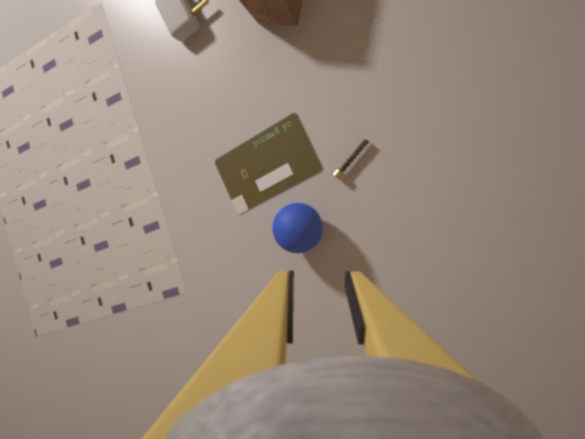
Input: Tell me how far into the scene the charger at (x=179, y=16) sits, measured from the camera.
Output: 30cm
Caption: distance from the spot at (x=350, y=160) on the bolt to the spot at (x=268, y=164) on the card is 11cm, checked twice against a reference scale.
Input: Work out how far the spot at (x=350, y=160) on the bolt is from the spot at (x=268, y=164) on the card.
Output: 11cm
